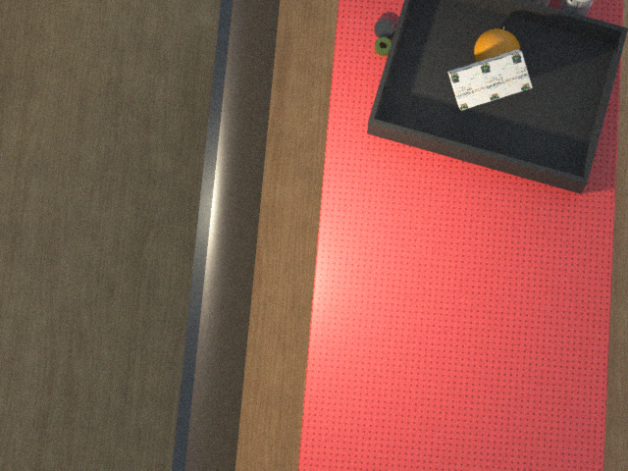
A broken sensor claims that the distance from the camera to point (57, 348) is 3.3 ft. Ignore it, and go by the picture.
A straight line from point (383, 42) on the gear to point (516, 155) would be 1.1 ft long.
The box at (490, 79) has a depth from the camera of 8.7 ft.
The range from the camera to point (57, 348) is 11.6 ft.
